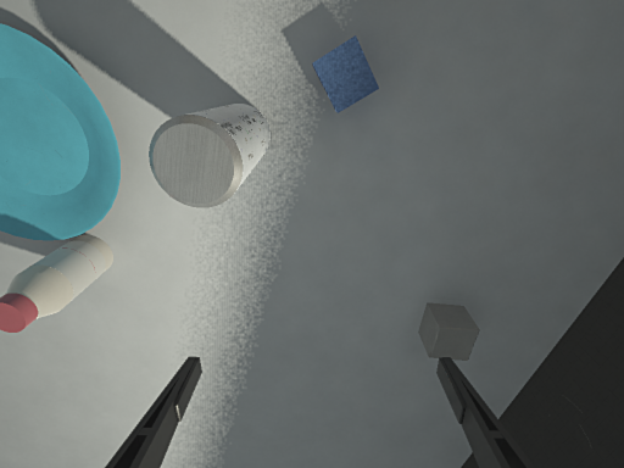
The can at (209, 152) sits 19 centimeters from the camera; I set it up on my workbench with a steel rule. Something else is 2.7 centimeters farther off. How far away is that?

That would be 21.7 centimeters.

